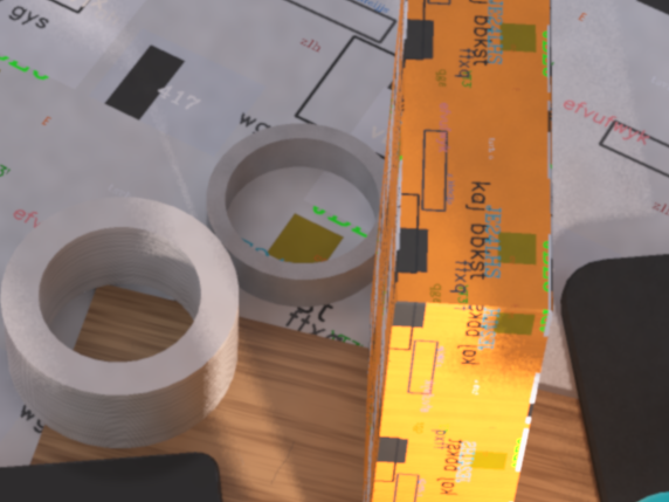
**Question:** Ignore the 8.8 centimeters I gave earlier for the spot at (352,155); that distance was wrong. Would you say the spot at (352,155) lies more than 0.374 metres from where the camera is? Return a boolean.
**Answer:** true

